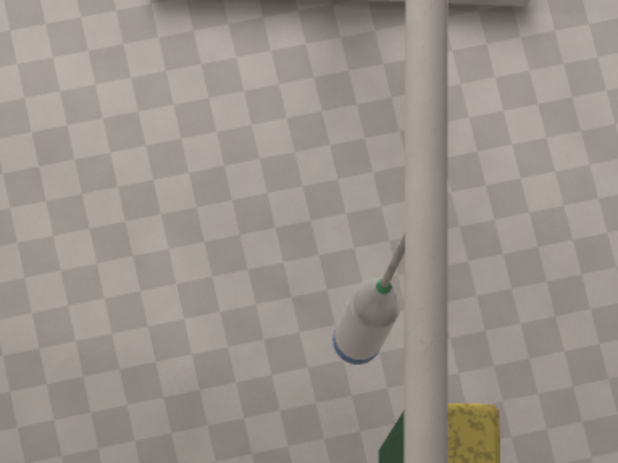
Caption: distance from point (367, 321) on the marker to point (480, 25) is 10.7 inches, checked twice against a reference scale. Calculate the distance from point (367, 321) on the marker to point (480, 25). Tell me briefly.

Point (367, 321) on the marker and point (480, 25) are 10.7 inches apart.

